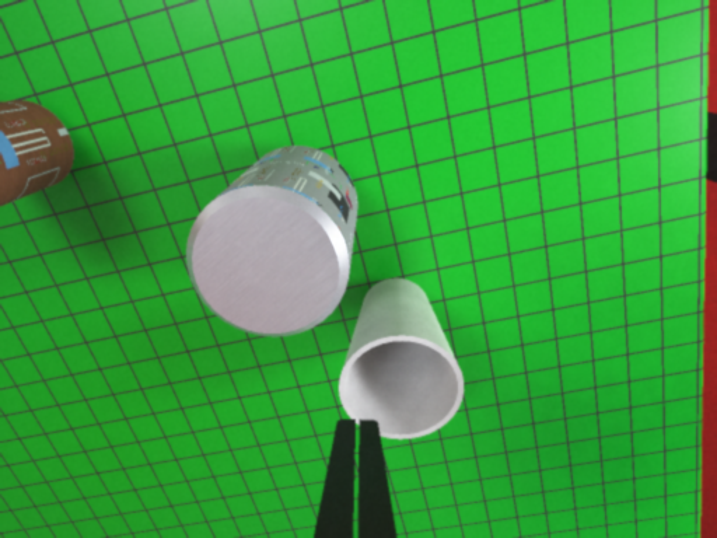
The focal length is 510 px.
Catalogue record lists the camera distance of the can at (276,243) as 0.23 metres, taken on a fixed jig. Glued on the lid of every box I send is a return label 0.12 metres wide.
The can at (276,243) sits 0.23 metres from the camera.
